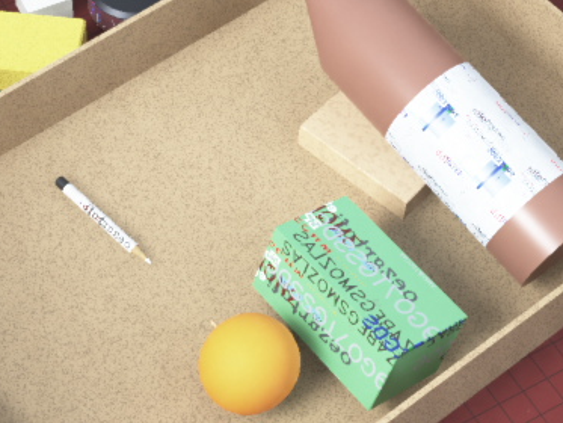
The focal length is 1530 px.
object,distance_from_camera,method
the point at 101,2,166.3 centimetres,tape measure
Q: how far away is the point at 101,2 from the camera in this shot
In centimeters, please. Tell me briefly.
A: Using the given value, 166.3 centimetres.
